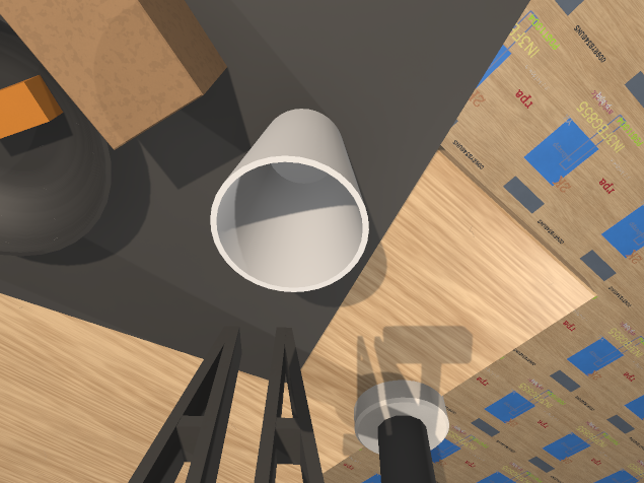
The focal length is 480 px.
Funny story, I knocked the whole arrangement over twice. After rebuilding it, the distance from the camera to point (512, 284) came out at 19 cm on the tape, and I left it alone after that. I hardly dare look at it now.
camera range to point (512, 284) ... 19 cm
